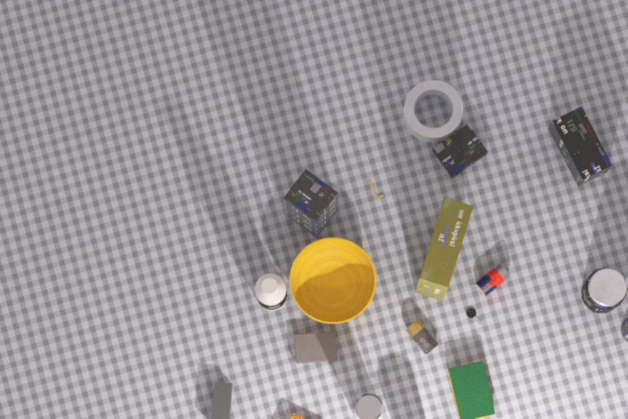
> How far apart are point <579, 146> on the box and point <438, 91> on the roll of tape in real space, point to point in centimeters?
29 cm.
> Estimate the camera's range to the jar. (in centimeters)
389 cm.
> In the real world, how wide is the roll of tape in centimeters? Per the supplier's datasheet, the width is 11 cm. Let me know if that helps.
11 cm.
